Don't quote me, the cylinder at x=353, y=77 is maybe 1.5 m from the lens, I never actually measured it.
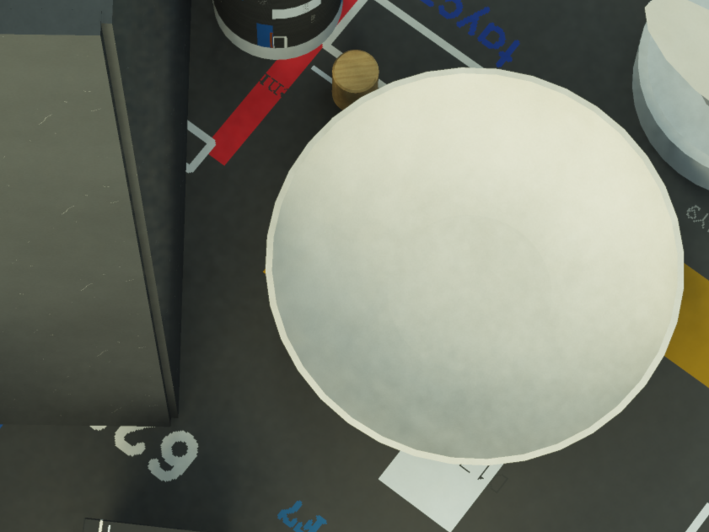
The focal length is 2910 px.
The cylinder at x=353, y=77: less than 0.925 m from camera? nope
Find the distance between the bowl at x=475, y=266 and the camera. 1.399 m
